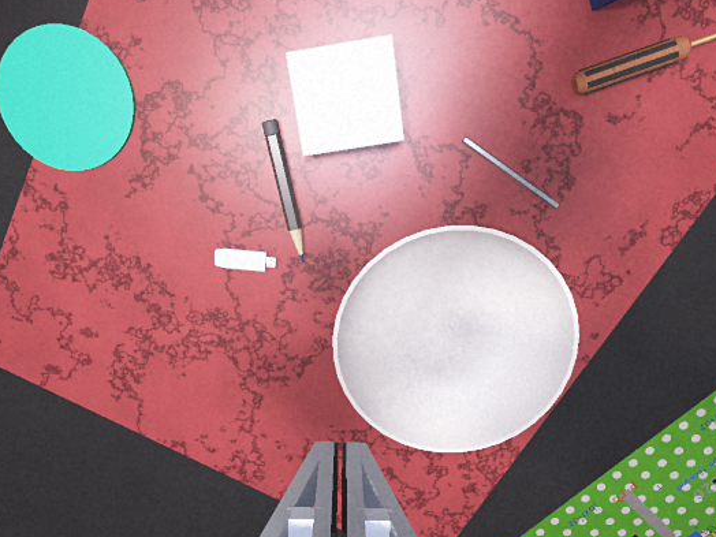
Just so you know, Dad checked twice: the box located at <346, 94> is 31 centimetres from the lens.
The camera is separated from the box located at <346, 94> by 31 centimetres.
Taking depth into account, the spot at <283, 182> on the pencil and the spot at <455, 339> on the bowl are 17 centimetres apart.
